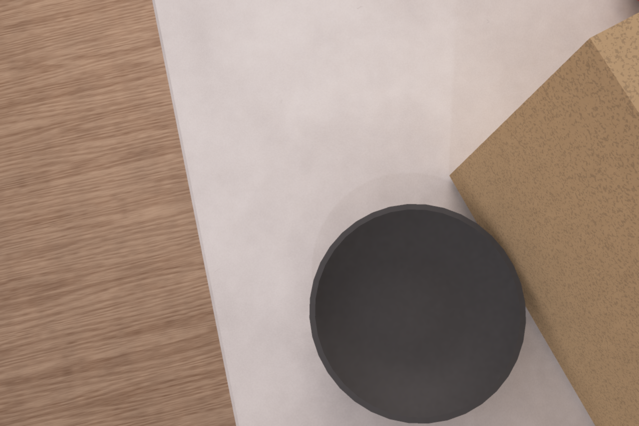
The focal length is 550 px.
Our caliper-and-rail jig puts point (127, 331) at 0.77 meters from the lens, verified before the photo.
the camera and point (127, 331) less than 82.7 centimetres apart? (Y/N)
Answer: Y
